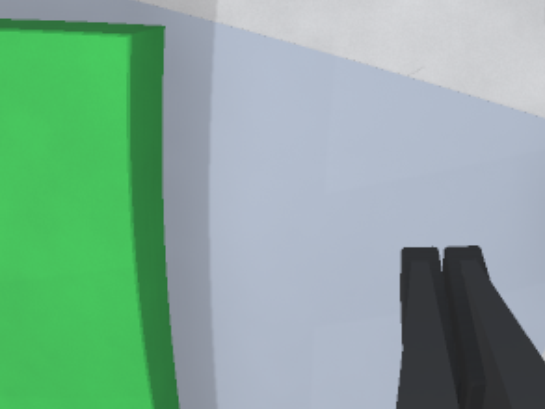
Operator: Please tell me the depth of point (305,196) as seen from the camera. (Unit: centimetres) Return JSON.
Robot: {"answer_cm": 21}
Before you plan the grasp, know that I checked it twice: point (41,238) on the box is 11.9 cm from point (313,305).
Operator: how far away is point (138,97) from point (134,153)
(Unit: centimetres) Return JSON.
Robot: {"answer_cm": 1.9}
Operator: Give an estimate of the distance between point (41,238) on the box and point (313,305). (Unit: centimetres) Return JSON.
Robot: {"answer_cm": 11.9}
